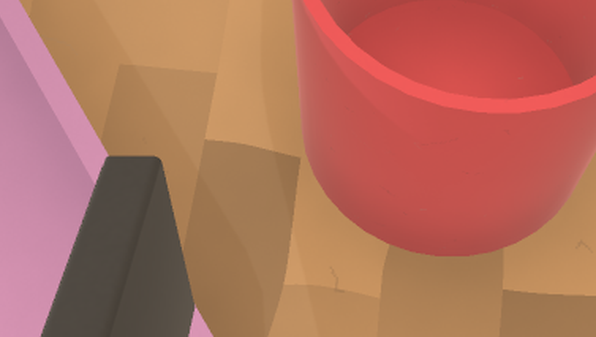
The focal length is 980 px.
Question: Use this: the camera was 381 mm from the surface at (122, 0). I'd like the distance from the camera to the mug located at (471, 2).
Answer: roughly 370 mm

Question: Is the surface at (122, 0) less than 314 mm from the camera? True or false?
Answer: false

